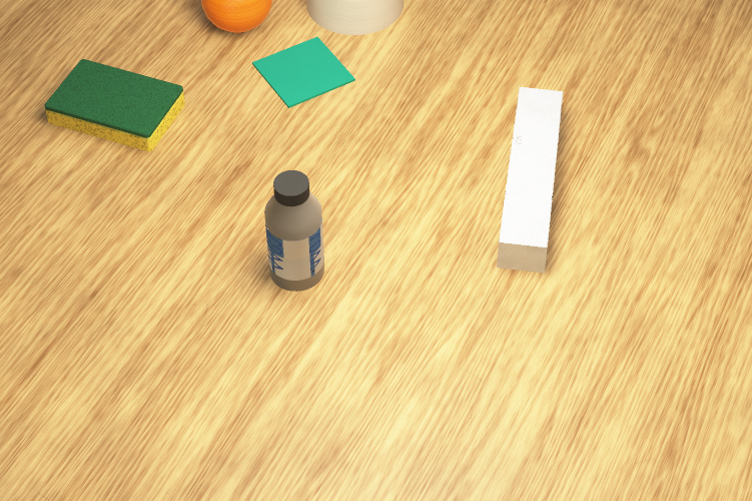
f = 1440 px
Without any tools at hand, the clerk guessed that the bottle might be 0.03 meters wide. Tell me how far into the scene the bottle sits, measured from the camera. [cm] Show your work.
True size ≈ 4.7 cm
Endpoints: (266, 232), (321, 229)
Apparent size = √((321 − 266)² + (232 − 229)²) = 55 px
Depth = focal length × true size ÷ apparent size = 1440 × 4.7 ÷ 55 = 123.1 cm
